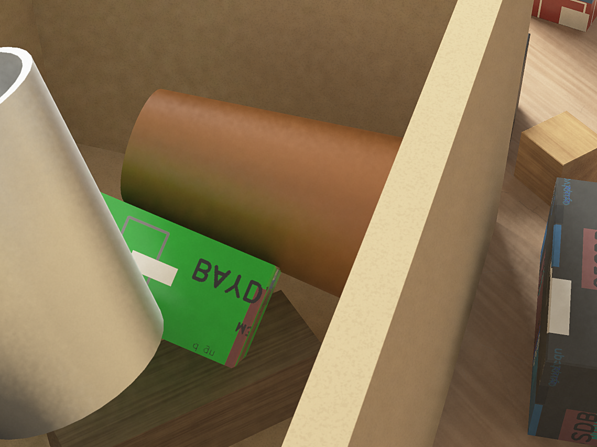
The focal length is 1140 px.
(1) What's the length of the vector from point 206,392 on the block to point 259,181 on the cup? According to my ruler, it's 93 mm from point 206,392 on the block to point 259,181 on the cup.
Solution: 93 mm
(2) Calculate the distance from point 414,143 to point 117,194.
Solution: I get 328 mm.
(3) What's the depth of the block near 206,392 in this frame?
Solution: The camera is 473 mm from the block near 206,392.
